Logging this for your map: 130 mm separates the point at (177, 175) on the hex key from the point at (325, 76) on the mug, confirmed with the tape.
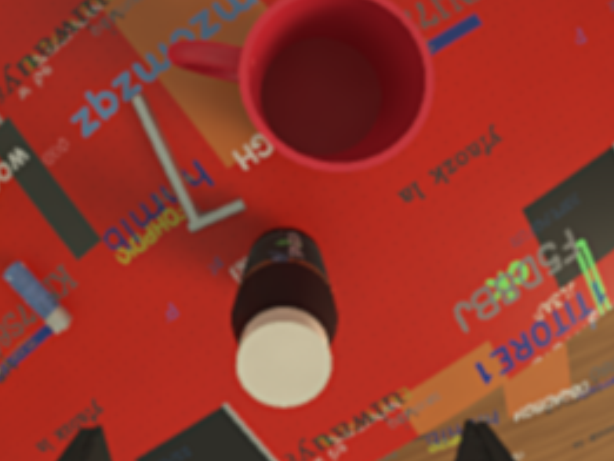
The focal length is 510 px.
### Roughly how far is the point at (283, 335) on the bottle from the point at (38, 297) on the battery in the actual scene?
I get 262 mm.

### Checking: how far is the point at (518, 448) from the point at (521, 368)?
Straight line: 90 mm.

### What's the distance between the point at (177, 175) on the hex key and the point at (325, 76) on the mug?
Straight line: 130 mm.

